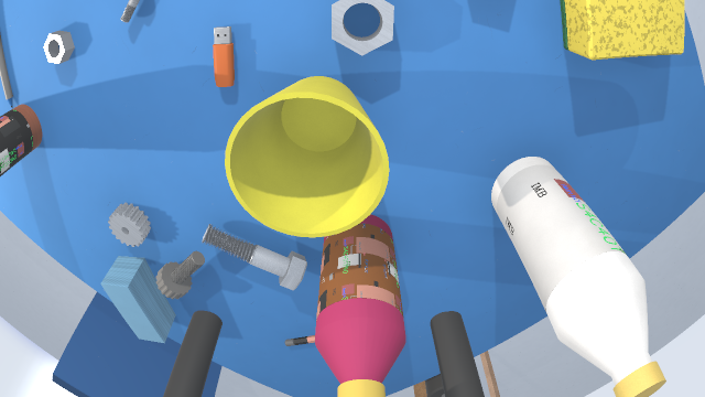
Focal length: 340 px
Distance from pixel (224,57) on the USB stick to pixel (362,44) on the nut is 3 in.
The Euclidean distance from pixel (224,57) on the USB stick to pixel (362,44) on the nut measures 3 in.
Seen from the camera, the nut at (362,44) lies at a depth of 6 in.
